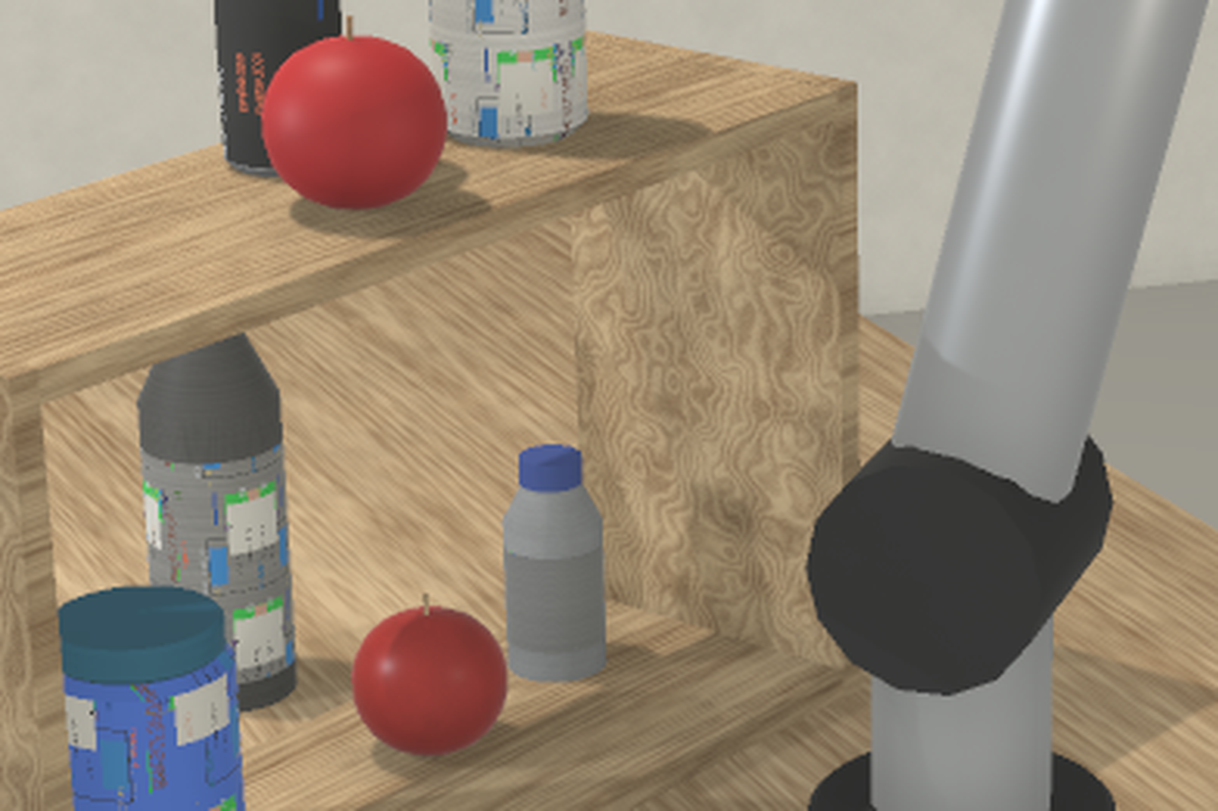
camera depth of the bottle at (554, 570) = 1.88 meters
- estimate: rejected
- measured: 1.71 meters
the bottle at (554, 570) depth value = 1.71 meters
